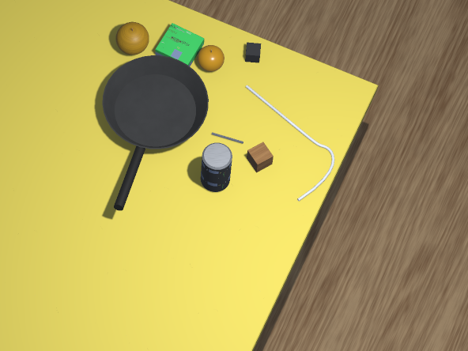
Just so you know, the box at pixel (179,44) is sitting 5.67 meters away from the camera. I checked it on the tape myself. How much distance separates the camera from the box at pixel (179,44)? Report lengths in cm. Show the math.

Distance from the camera = 567.0 cm (your figure)
There's nothing to calculate: the depth is 567.0 cm.
